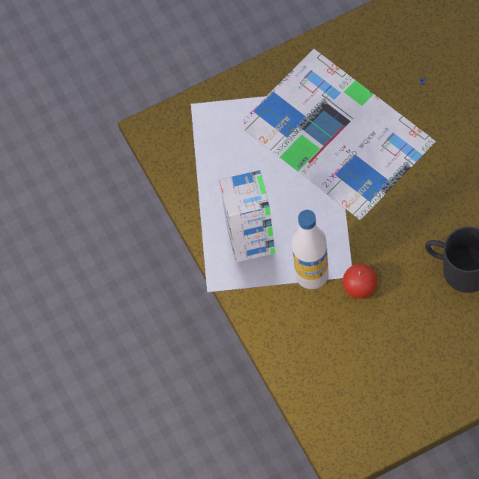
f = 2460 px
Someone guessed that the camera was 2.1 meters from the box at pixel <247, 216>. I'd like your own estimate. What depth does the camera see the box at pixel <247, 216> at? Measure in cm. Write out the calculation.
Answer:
Physical size ≈ 7.7 cm
Opposite edges: (226, 221), (270, 211)
Size in the image = √((270 − 226)² + (221 − 211)²) = 45 px
Depth = focal length × physical size / size in the image = 2460 × 7.7 / 45 = 420.9 cm
